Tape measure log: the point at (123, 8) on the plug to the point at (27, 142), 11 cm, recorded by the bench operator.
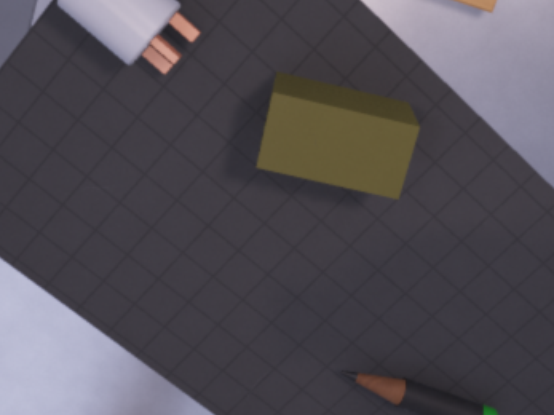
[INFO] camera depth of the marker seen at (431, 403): 48 cm
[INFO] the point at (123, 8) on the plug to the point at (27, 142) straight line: 11 cm
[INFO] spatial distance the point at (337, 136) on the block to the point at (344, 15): 7 cm
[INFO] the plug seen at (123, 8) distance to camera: 38.1 cm
